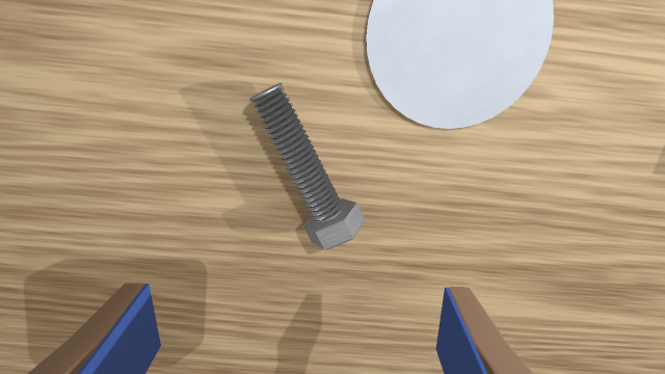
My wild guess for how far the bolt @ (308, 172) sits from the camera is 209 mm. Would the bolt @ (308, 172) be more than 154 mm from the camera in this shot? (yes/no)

Yes

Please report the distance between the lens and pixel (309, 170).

About 211 mm

